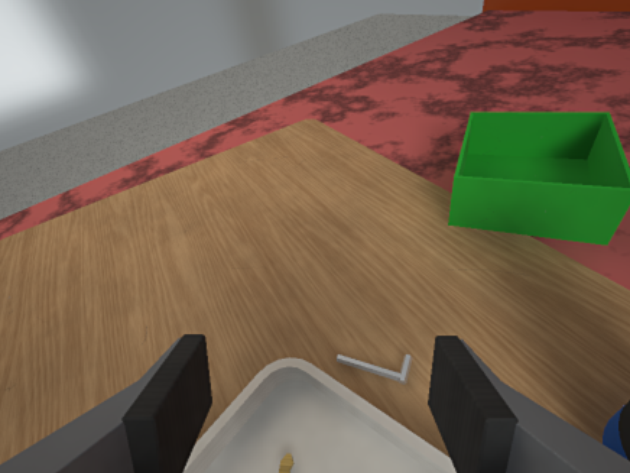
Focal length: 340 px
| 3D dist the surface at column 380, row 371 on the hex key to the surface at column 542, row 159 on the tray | 9 in |
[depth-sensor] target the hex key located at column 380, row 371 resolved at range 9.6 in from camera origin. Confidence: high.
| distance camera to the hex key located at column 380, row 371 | 9.6 in |
